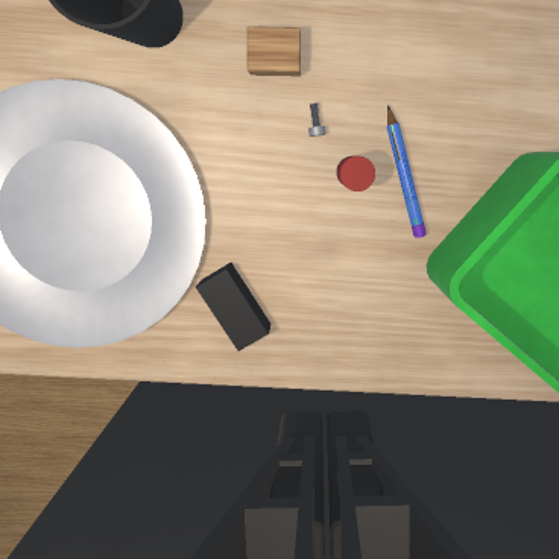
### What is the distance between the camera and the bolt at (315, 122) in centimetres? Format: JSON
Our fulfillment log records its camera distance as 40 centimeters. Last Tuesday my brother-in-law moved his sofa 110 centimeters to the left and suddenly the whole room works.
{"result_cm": 40}

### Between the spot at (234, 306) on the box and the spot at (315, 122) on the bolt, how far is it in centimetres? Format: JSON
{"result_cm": 18.1}

